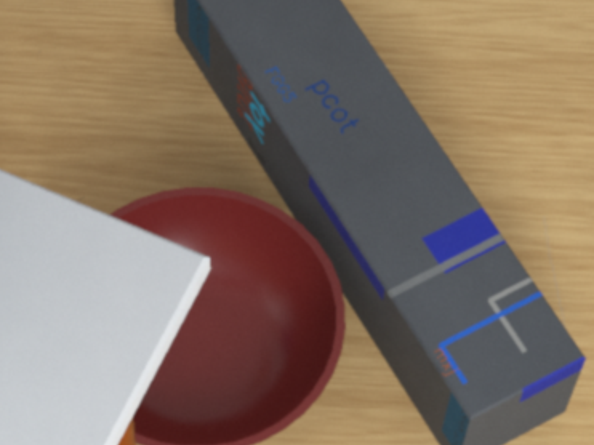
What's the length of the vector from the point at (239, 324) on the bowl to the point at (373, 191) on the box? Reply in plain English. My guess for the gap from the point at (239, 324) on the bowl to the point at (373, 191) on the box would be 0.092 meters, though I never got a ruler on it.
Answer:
I get 0.067 meters.
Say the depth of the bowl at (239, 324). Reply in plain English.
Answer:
Close to 0.681 meters.
